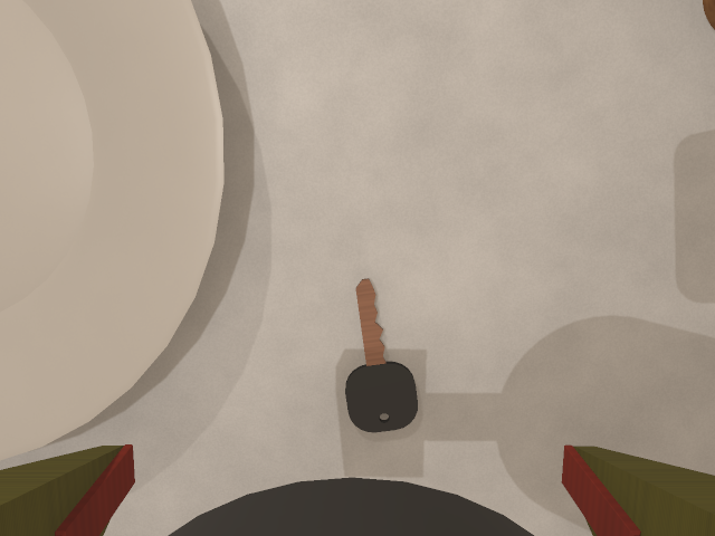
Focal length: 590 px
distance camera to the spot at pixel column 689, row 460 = 238 millimeters
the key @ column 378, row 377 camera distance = 229 millimeters
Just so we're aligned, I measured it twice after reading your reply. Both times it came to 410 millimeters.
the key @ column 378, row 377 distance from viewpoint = 410 millimeters
